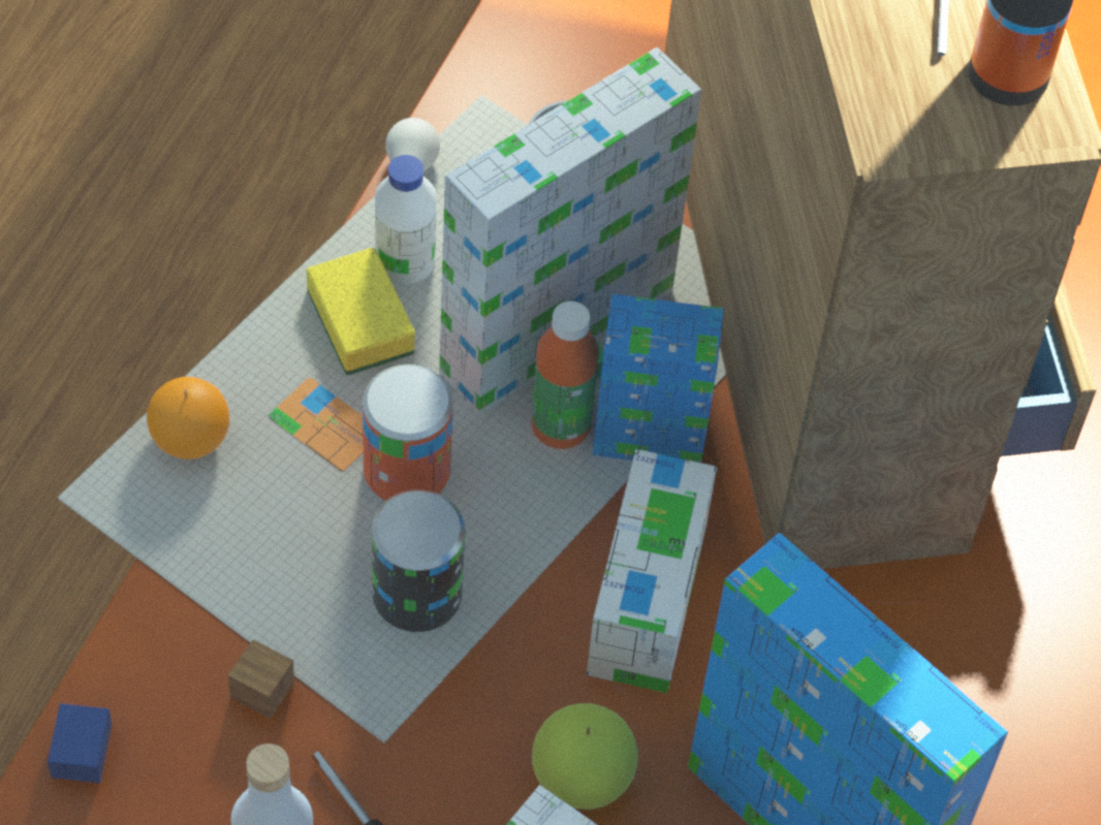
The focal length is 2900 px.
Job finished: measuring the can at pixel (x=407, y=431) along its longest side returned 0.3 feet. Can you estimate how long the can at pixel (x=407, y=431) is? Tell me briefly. Based on your figure, 0.3 feet.
